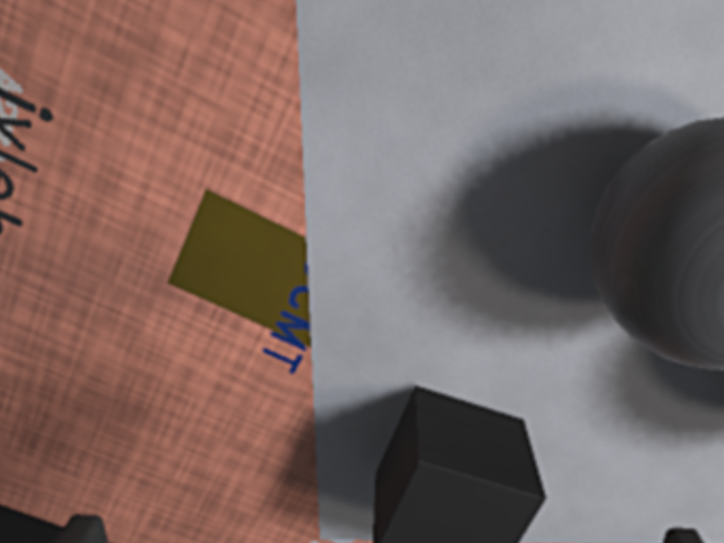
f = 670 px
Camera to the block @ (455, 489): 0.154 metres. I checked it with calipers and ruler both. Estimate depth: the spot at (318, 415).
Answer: 0.187 metres
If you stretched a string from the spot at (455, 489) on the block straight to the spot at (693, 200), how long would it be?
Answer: 0.083 metres
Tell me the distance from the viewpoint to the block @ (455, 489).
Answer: 0.154 metres
